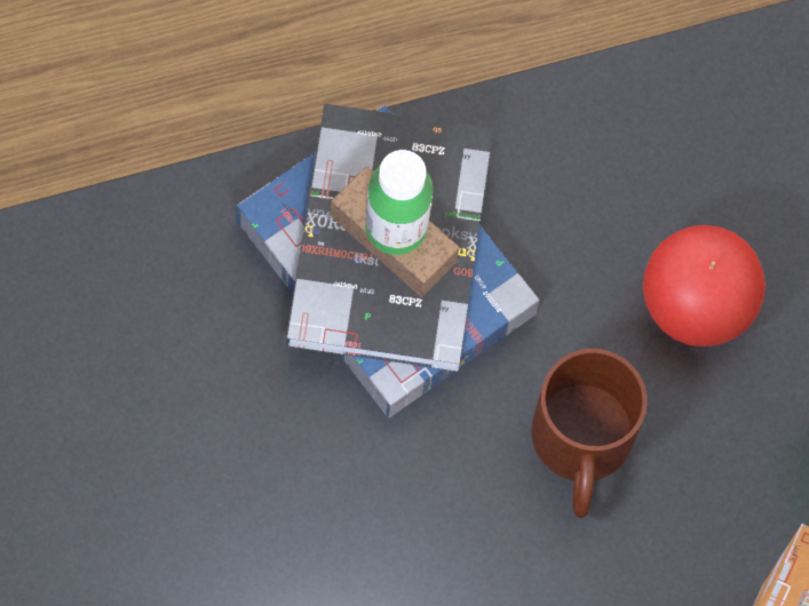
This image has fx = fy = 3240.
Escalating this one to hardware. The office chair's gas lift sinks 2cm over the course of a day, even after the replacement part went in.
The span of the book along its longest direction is 18cm.
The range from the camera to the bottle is 213cm.
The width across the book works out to 12cm.
